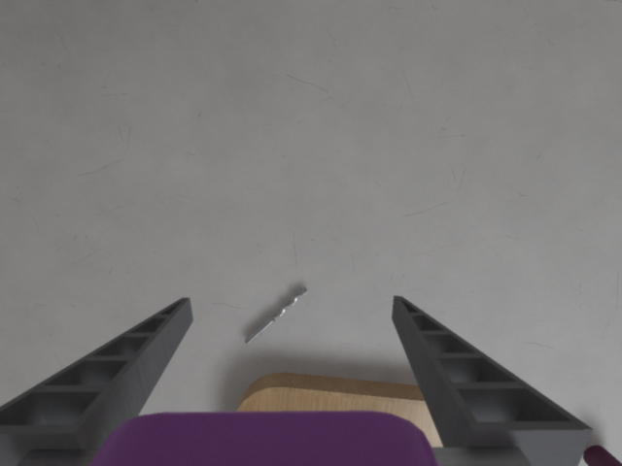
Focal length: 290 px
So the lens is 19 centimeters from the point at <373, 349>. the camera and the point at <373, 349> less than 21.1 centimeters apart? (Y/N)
Y.
